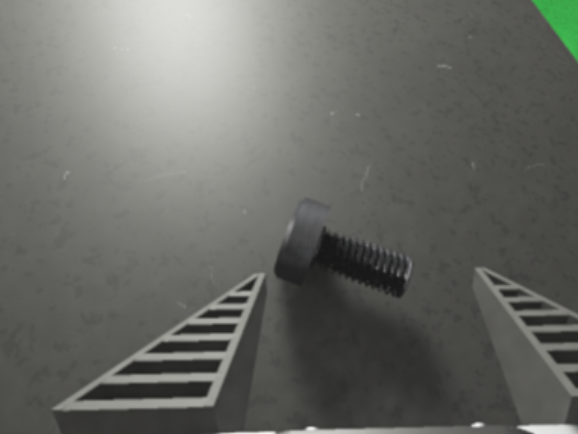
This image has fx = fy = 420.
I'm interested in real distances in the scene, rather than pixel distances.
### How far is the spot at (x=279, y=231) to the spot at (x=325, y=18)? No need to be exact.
0.19 meters

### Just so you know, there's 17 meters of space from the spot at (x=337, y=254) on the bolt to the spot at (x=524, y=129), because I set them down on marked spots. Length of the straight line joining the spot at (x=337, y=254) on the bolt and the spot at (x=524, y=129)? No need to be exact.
It looks closer to 0.19 meters, so I'd double-check that 17 meters.

